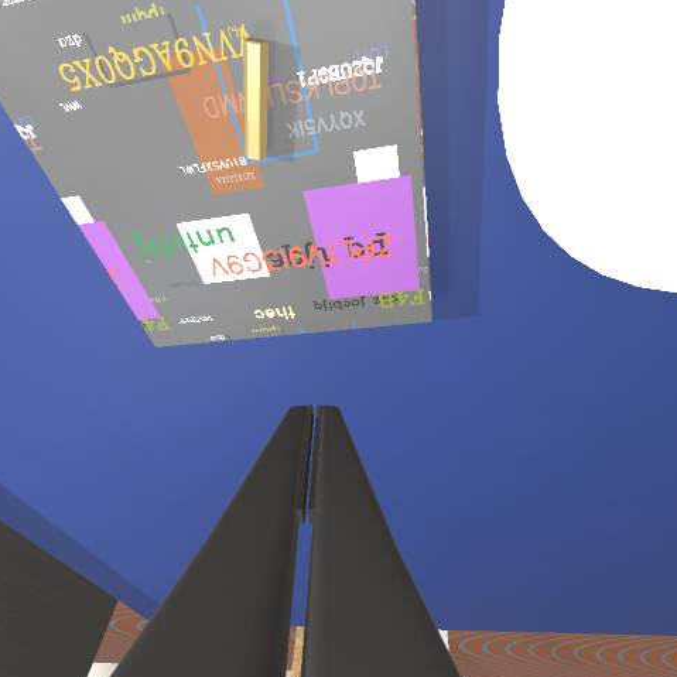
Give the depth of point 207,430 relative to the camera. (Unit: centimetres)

36.1

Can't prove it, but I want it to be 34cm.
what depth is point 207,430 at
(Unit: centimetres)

36.1

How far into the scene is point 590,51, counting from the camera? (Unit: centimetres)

16.4

